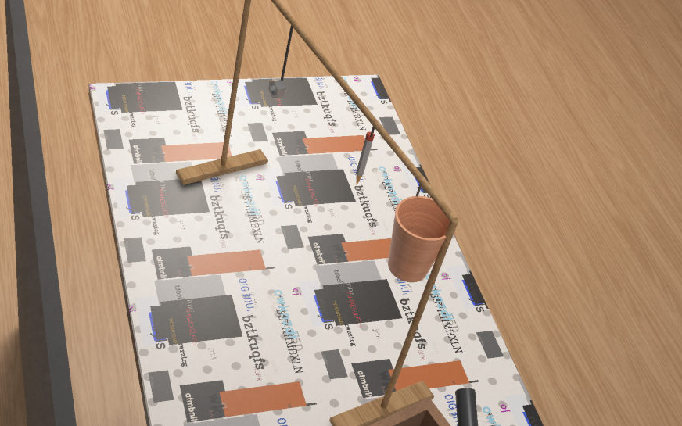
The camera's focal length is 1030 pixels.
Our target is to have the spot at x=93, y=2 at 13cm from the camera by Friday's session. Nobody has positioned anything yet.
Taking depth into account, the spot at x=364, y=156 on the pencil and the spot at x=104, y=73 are 179cm apart.
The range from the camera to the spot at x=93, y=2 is 318cm.
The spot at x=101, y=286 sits 243cm from the camera.
